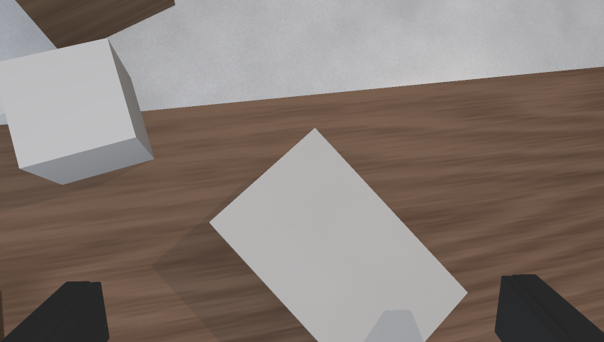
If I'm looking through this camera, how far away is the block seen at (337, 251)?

The camera sees the block seen at (337, 251) at a depth of 5.6 inches.

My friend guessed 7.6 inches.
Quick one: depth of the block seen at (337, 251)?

The camera sees the block seen at (337, 251) at a depth of 5.6 inches.

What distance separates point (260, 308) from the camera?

Point (260, 308) sits 7 inches from the camera.

